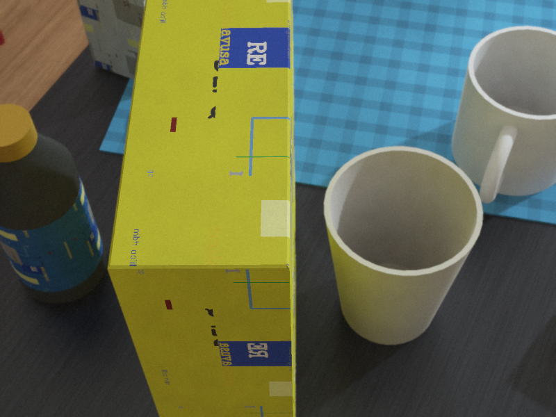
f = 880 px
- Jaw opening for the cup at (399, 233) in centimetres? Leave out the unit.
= 8
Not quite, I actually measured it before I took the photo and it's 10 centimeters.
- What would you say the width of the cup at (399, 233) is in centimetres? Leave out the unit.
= 10
